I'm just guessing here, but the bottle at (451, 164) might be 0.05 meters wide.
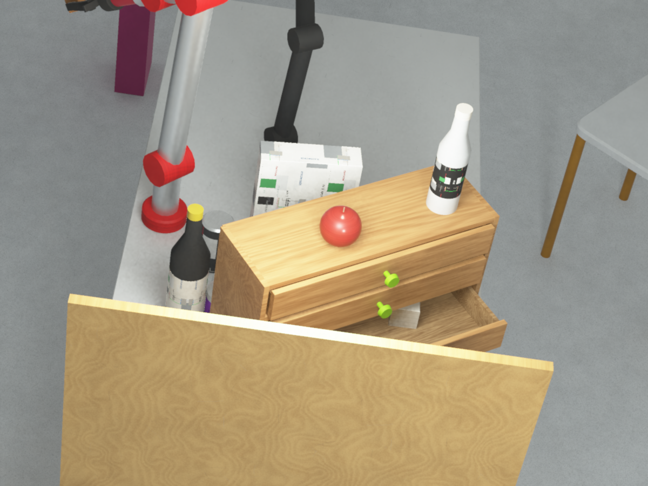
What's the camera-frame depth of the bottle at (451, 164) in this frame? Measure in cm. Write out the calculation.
True span ≈ 5.9 cm
Edges: (437, 155), (468, 162)
Span in pixels = sqrt((468 - 437)^2 + (162 - 155)^2) = 32 px
Focal length ≈ 1680 px
Distance = focal length * true span / span in pixels = 1680 * 5.9 / 32 = 309.8 cm
